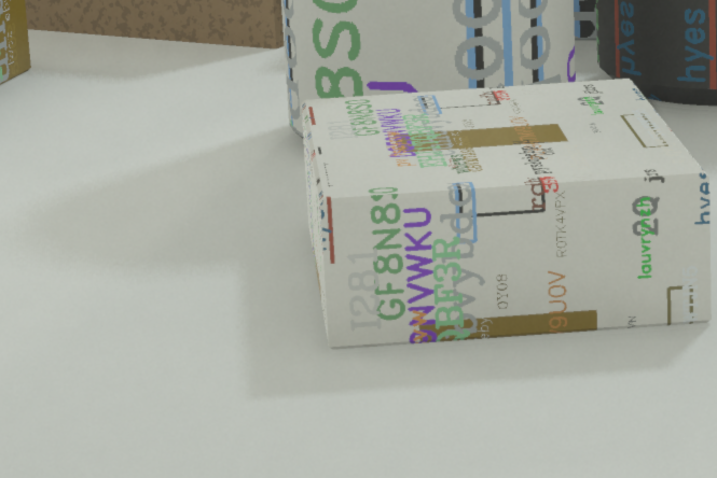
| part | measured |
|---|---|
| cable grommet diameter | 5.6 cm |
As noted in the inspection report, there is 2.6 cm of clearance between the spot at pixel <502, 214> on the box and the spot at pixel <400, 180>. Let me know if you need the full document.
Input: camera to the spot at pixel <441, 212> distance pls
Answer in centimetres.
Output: 54.1
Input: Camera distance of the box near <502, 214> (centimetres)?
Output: 54.2
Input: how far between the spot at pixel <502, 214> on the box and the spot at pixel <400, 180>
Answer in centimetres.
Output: 2.6
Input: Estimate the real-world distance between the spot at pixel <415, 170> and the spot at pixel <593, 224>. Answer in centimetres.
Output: 4.5
